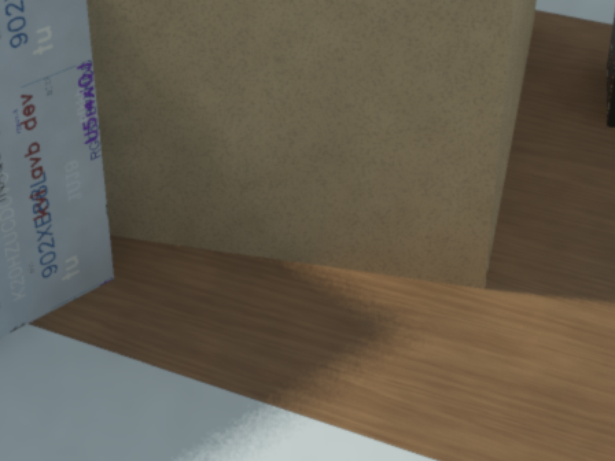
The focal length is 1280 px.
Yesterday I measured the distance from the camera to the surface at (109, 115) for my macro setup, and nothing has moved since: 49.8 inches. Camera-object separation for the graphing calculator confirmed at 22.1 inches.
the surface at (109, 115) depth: 49.8 inches.
